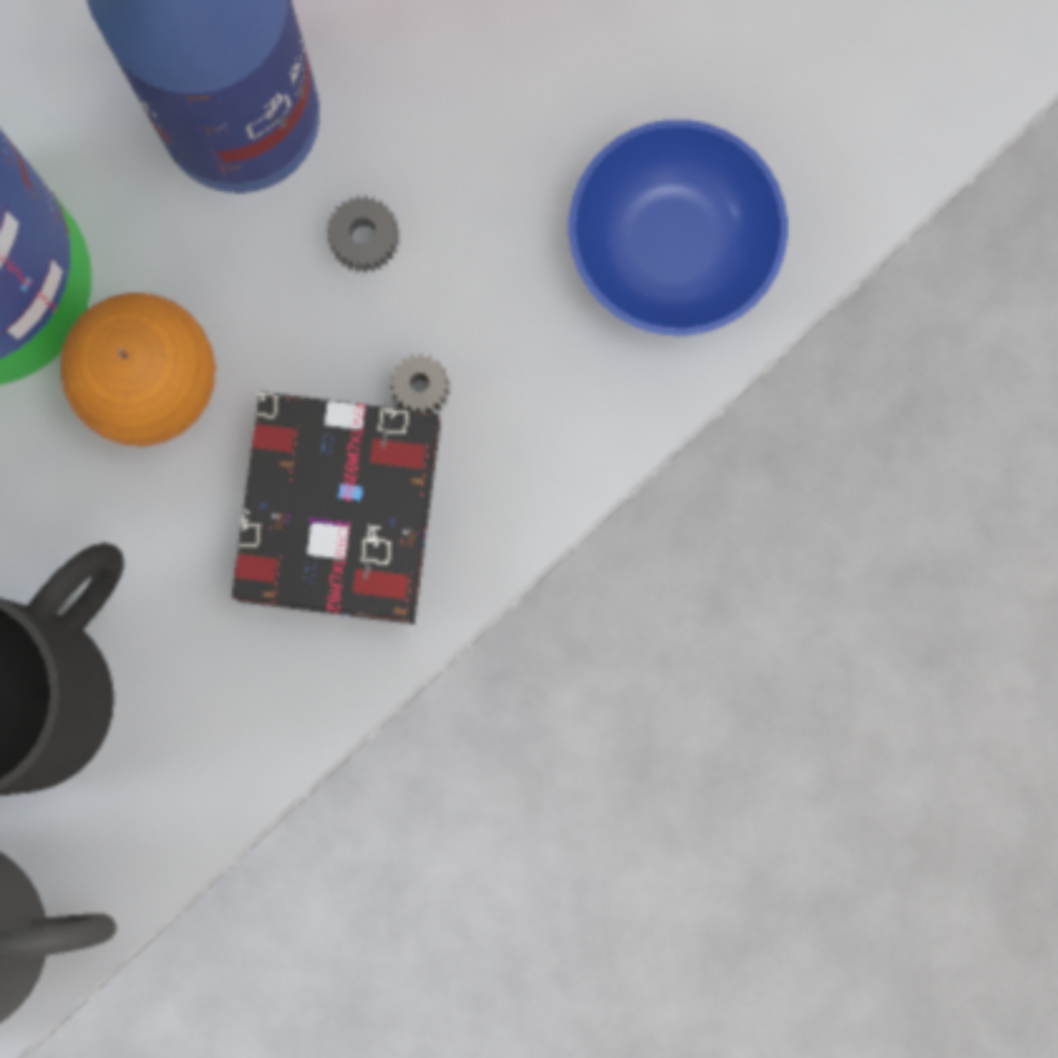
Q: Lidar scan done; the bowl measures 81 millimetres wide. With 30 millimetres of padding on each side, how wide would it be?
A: 141 millimetres
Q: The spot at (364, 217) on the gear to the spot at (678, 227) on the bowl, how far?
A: 121 millimetres
